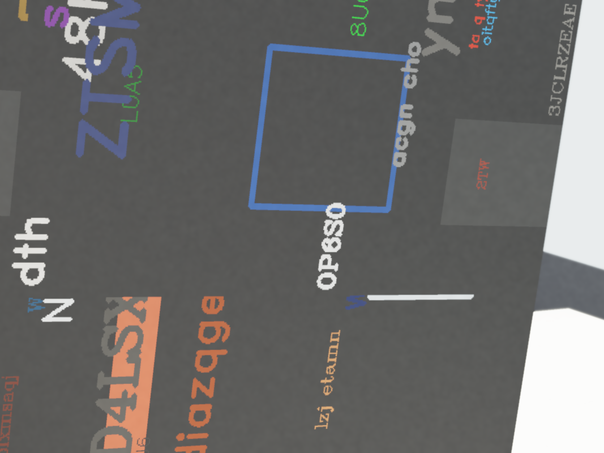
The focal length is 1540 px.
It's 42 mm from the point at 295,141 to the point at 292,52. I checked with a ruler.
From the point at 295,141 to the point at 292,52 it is 42 mm.
